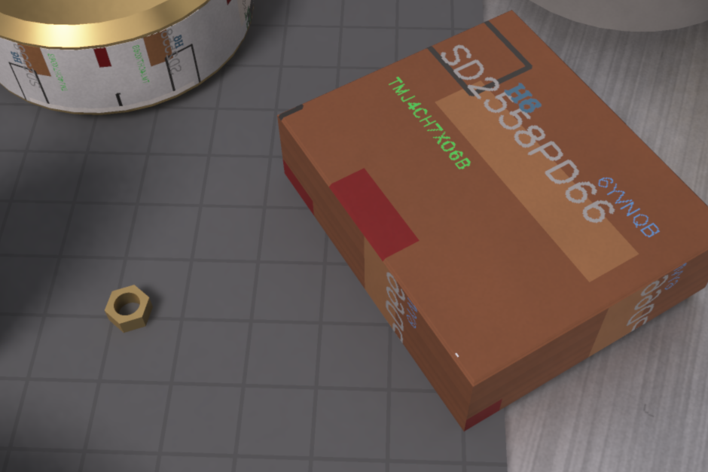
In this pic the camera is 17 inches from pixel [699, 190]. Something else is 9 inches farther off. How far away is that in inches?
26 inches
